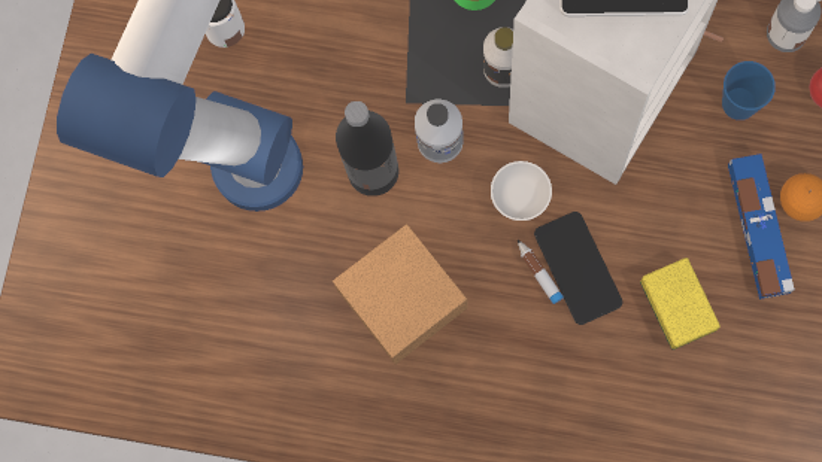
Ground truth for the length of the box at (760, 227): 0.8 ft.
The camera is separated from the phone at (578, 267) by 8.3 ft.
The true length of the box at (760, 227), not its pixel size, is 0.8 ft.
